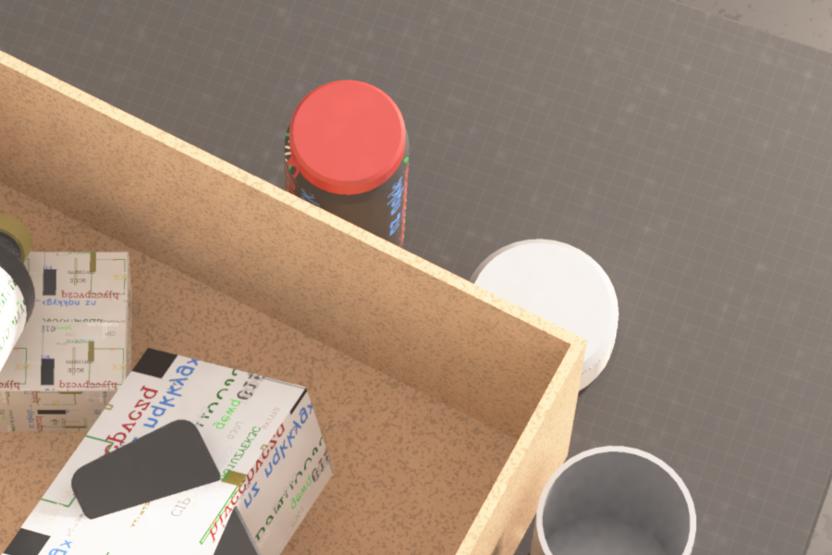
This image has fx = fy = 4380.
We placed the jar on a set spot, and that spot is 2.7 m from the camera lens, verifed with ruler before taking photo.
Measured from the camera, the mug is 2.79 m away.
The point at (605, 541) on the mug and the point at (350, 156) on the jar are 0.3 m apart.
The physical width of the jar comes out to 0.08 m.
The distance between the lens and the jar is 2.7 m.
